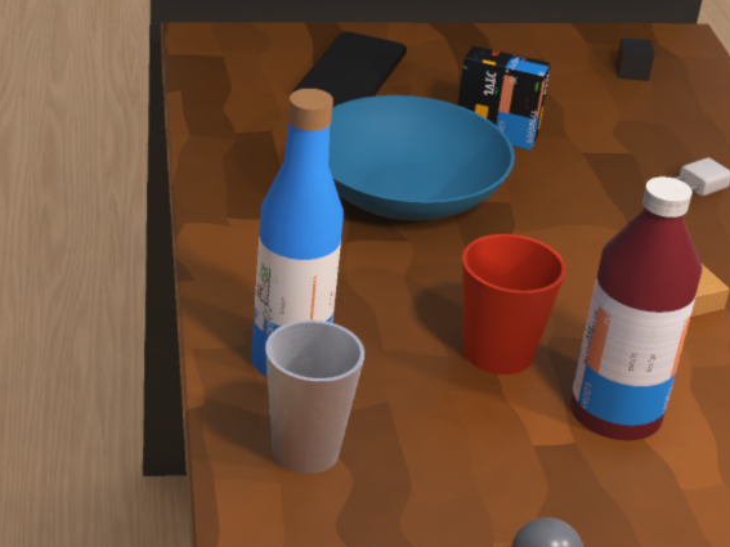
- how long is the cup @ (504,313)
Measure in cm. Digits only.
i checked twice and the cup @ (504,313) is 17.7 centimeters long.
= 17.7
